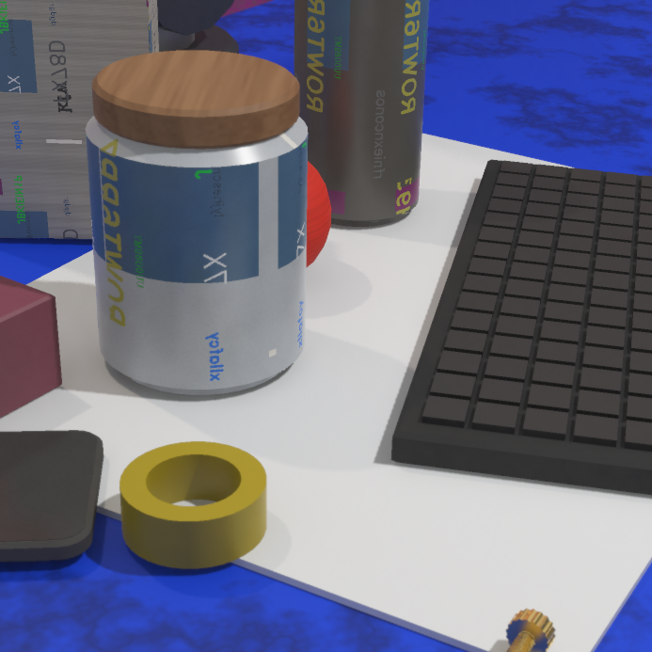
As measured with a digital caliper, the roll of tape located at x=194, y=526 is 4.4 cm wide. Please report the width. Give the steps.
True size = 4.4 cm (as stated)
So the width is 4.4 cm.
